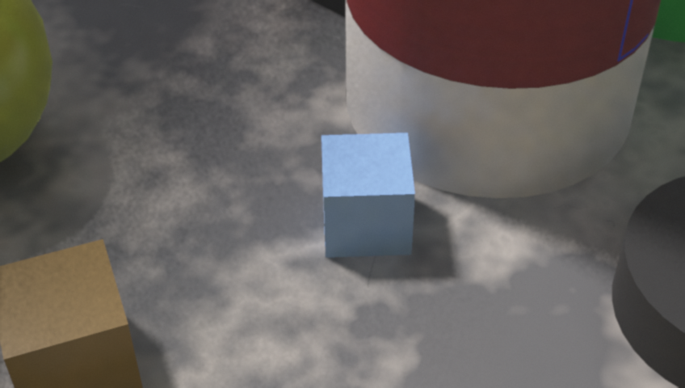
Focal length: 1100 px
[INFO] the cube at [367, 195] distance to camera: 28 cm.
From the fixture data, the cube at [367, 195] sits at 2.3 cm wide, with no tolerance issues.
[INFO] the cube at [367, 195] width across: 2.3 cm.
